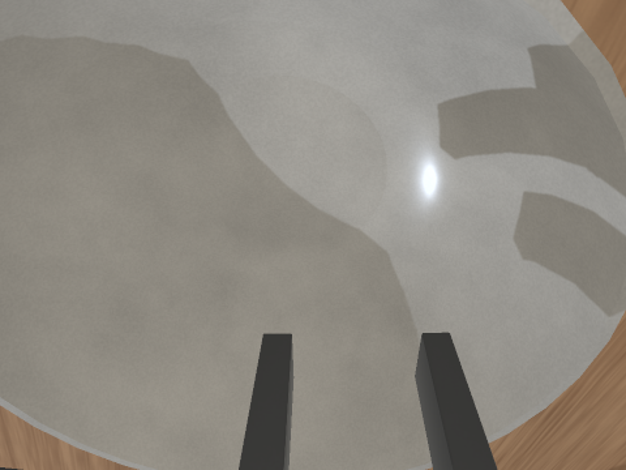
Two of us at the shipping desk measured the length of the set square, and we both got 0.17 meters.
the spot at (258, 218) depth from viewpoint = 0.18 meters
